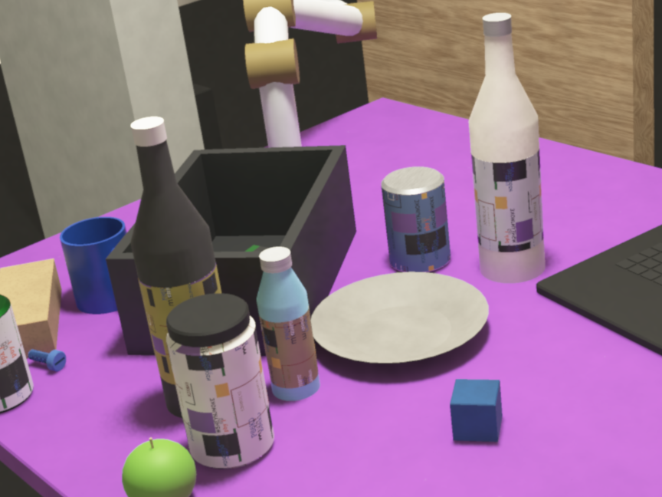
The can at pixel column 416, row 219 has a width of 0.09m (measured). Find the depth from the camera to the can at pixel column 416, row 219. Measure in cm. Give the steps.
Real size: about 9.0 cm (from the question)
Edges: (385, 223), (447, 217)
Apparent size = sqrt((447 - 385)^2 + (223 - 217)^2) = 62 px
Focal length: about 1190 px
Distance from the camera = focal length * real size / apparent size = 1190 * 9.0 / 62 = 172.7 cm
